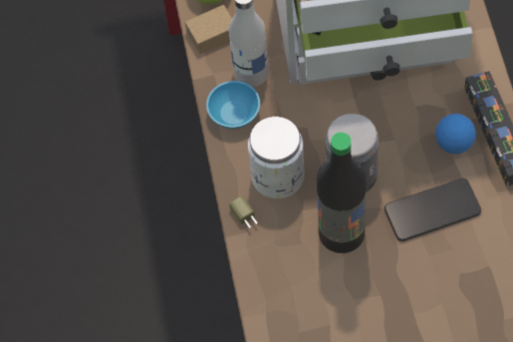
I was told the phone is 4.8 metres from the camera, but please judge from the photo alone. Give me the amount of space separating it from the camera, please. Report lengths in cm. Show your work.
Actual span ≈ 6.9 cm
Edge pixels: (426, 190), (439, 228)
Span in pixels = sqrt((439 - 426)^2 + (228 - 190)^2) = 40 px
Focal length ≈ 1580 px
Depth = focal length * actual span / span in pixels = 1580 * 6.9 / 40 = 272.6 cm
